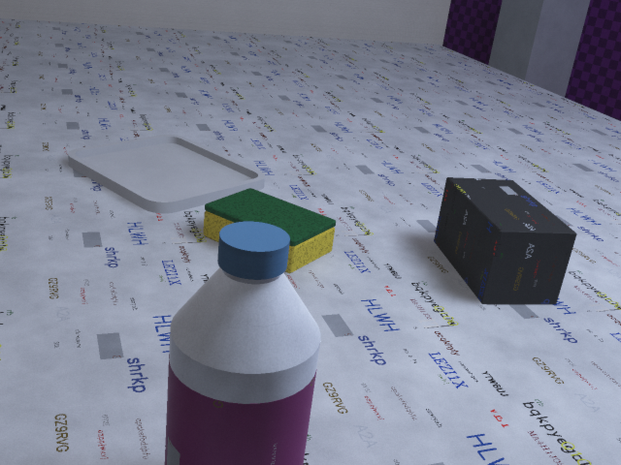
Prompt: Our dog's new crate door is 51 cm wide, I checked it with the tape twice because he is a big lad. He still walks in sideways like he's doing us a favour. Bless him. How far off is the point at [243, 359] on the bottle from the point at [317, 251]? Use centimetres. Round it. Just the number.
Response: 34

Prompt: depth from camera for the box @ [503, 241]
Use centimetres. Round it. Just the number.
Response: 57

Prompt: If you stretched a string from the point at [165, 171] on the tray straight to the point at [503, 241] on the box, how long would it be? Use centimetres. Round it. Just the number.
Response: 38

